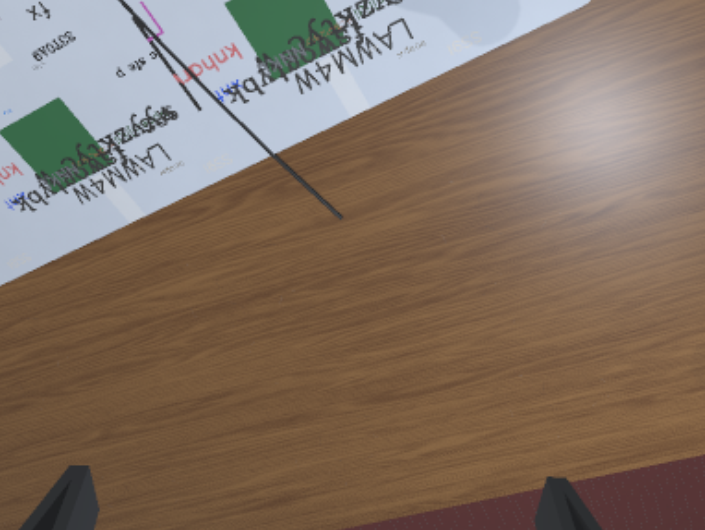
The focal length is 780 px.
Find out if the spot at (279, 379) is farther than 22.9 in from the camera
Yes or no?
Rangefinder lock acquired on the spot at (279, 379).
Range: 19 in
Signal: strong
no
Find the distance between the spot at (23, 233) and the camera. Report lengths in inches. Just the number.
16.1
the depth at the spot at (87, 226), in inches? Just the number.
16
